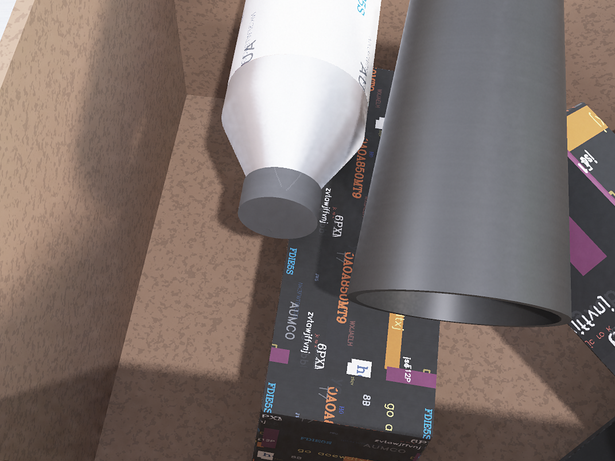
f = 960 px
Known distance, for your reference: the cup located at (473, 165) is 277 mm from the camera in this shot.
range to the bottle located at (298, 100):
353 mm
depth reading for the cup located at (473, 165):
277 mm
